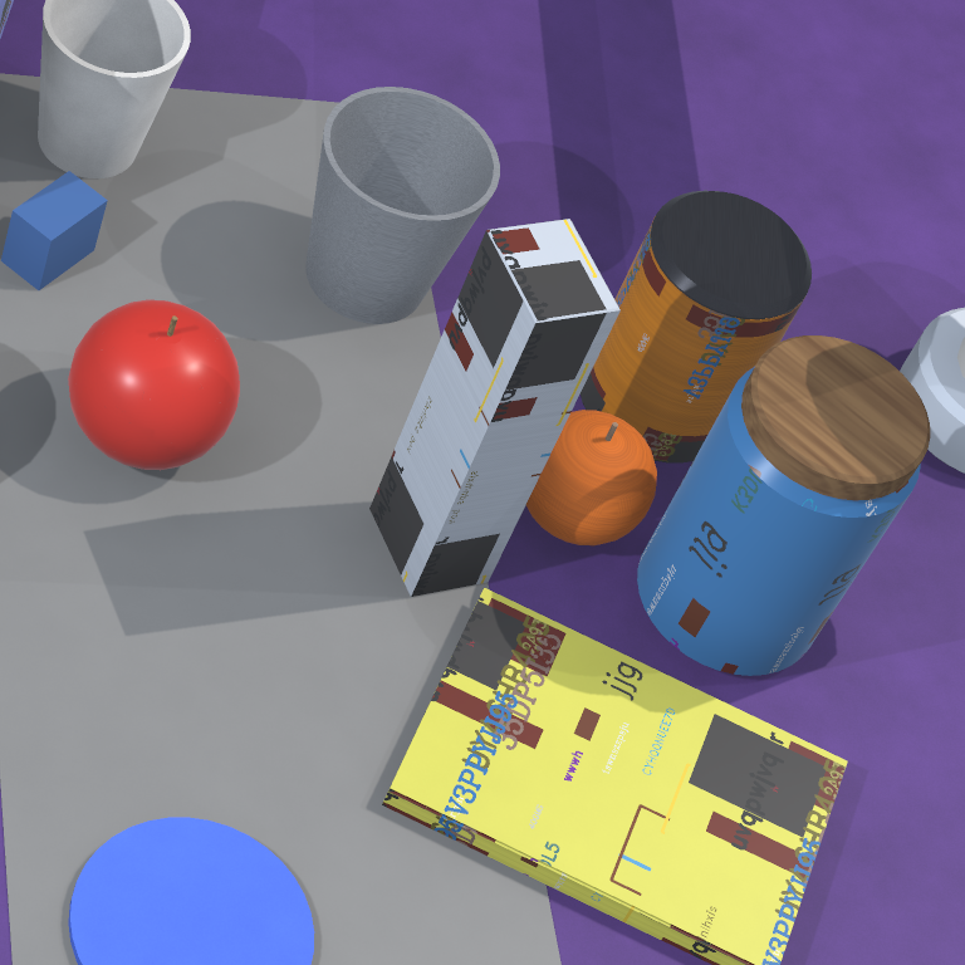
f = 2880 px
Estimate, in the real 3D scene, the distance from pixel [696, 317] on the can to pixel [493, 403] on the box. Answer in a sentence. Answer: Taking depth into account, pixel [696, 317] on the can and pixel [493, 403] on the box are 145 millimeters apart.
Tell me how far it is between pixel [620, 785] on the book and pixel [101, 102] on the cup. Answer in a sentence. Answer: Going straight from pixel [620, 785] on the book to pixel [101, 102] on the cup covers 383 millimeters.
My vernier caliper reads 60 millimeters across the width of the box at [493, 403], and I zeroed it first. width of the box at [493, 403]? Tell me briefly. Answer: The true width of the box at [493, 403] is 60 millimeters.
